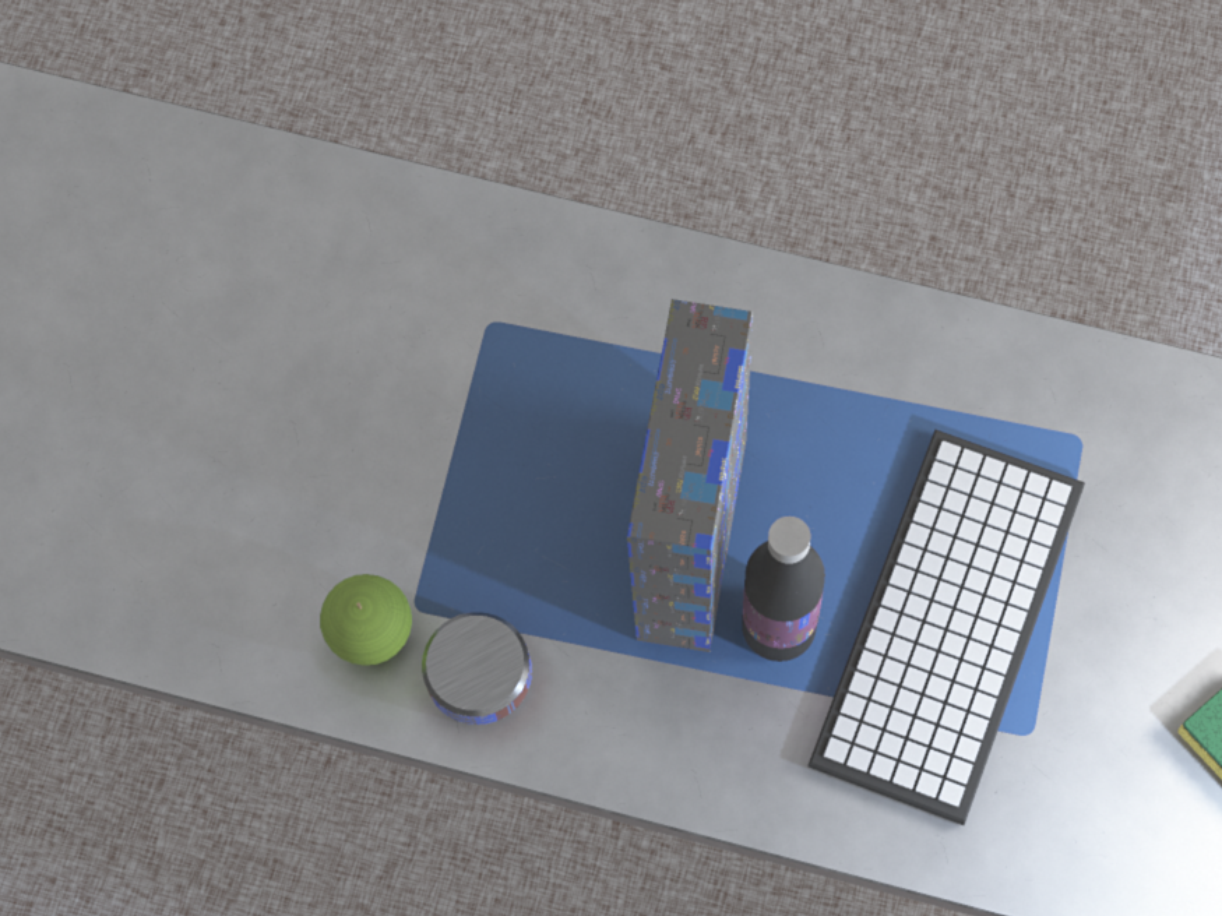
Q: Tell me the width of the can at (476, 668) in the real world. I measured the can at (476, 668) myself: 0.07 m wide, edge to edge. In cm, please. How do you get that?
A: Real size ≈ 7.0 cm, as given
Answer: 7.0 cm
